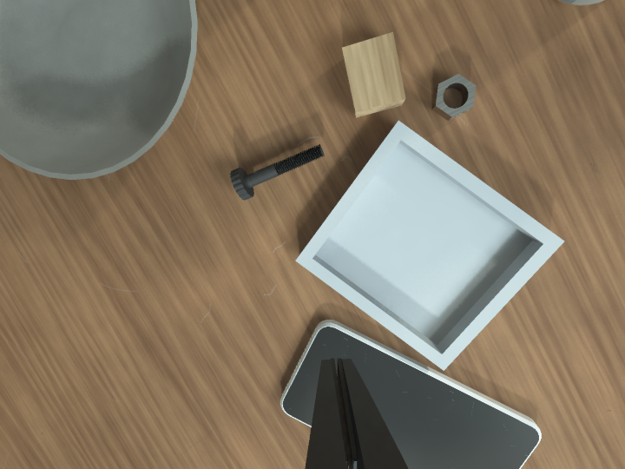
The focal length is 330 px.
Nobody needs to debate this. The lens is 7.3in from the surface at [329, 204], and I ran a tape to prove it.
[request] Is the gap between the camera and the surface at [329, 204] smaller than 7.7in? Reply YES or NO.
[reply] YES
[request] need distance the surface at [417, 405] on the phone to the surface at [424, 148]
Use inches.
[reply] I get 5.5in.
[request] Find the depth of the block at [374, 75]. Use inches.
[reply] 6.2in from the camera.
